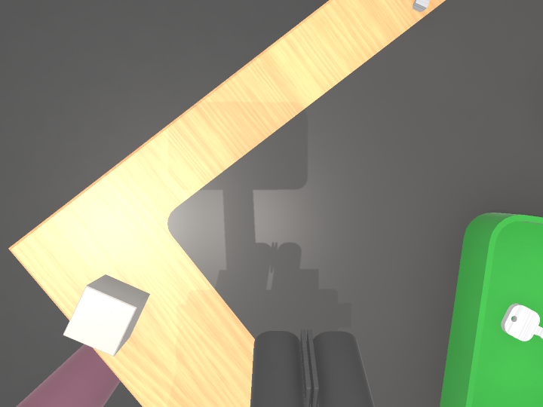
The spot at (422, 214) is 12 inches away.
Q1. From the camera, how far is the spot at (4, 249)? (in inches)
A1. 52.8 inches

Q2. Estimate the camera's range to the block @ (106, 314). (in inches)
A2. 10.1 inches

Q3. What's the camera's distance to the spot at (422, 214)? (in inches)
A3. 12 inches

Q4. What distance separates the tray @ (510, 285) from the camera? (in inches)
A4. 12.1 inches

